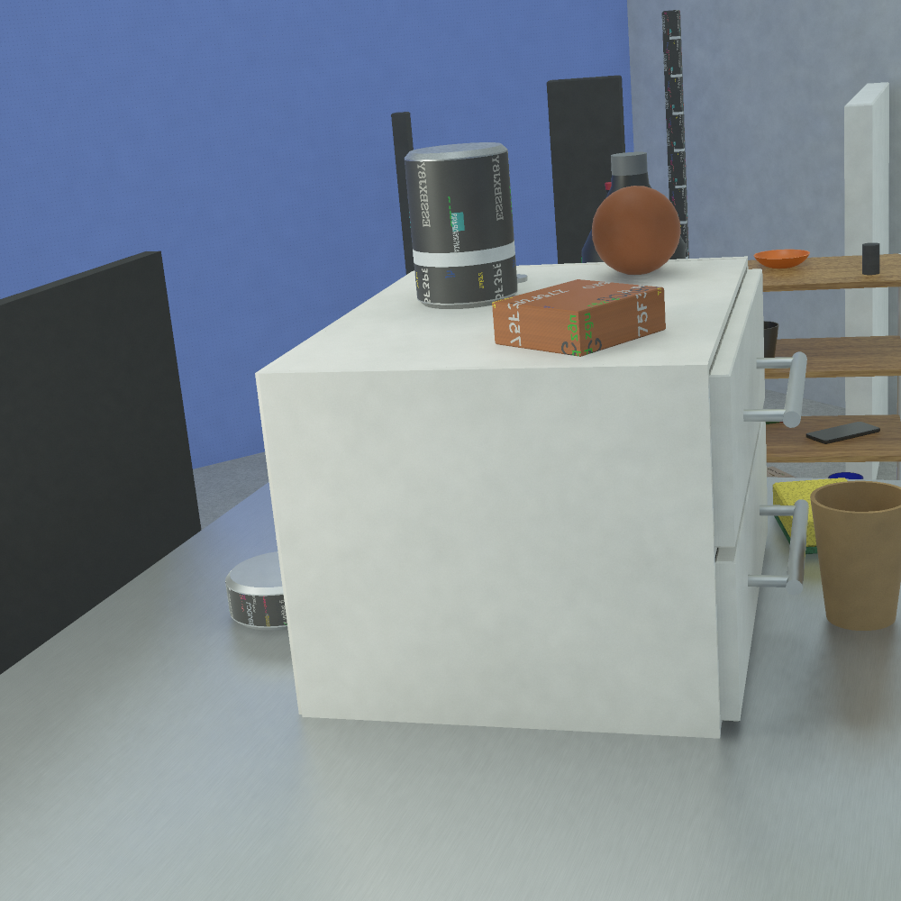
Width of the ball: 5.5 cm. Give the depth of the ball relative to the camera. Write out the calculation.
Actual span: about 5.5 cm (from the question)
Endpoints: (592, 230), (679, 230)
Apparent span = 679 - 592 = 87 px
Focal length: about 1410 px
Depth = focal length * actual span / apparent span = 1410 * 5.5 / 87 = 89.1 cm
